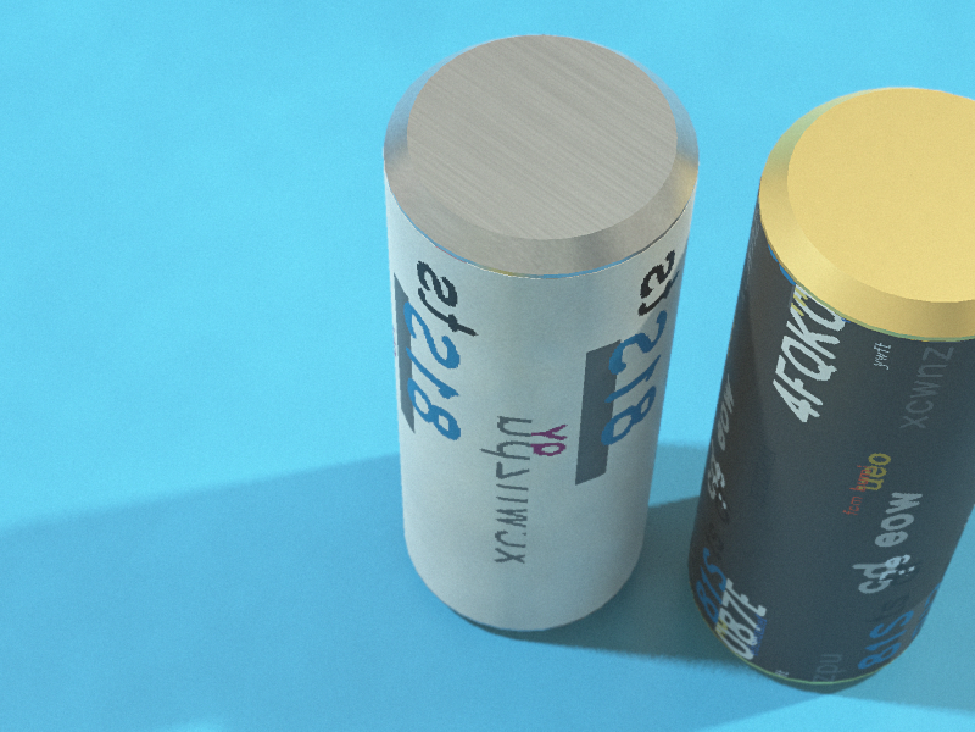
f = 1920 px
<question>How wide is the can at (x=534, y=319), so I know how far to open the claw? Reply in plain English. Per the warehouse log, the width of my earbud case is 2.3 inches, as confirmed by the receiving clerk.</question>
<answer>Somewhere near 2 inches.</answer>
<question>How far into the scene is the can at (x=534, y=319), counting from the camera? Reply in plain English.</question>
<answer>Somewhere near 12.5 inches.</answer>
